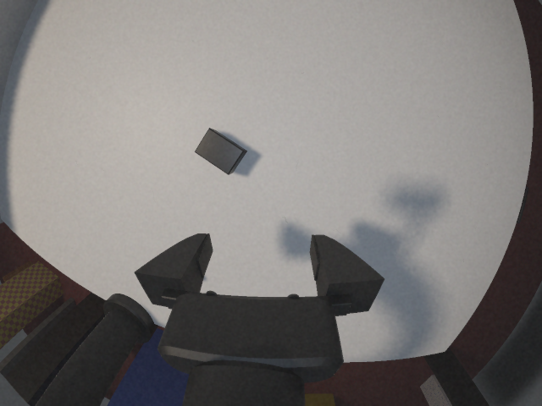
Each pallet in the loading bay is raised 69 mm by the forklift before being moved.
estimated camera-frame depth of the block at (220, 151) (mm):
176
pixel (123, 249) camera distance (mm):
226
